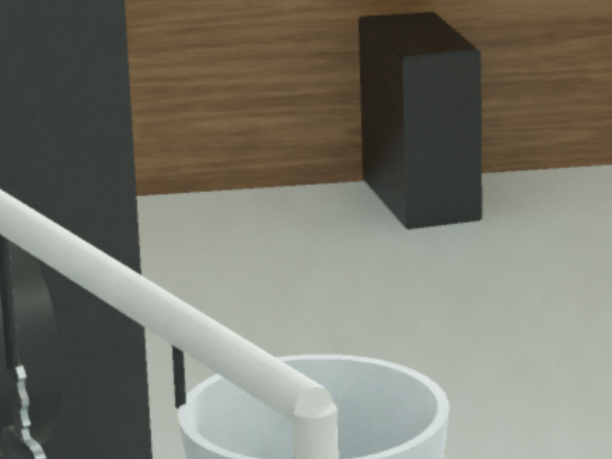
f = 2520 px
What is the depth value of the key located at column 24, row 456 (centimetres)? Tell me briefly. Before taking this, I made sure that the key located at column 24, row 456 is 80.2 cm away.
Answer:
The camera is 80.2 cm from the key located at column 24, row 456.
